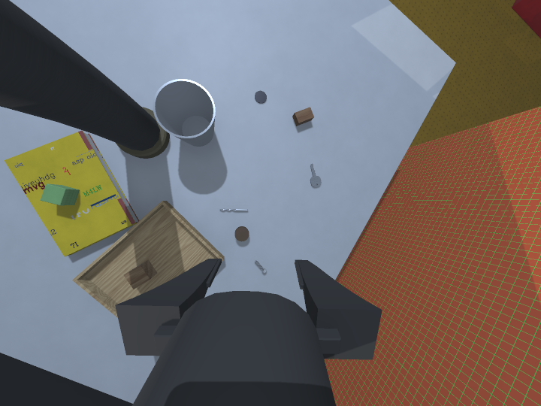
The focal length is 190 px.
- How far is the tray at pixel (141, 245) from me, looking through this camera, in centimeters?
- 35.3 centimeters
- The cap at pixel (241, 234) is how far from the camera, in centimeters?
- 37.2 centimeters
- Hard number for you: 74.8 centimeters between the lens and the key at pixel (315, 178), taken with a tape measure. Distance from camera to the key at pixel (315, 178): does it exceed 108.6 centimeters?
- no
